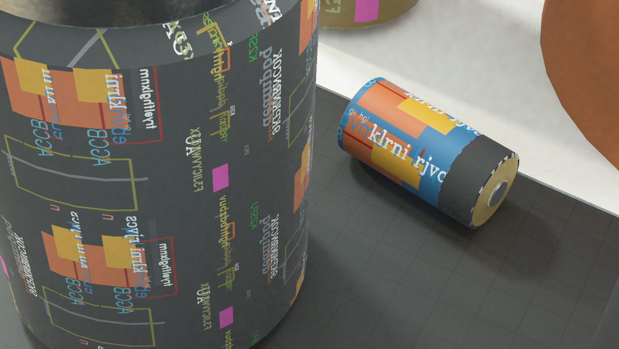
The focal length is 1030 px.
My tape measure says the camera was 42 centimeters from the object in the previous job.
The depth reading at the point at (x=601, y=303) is 29 centimeters.
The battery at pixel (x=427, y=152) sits 30 centimeters from the camera.
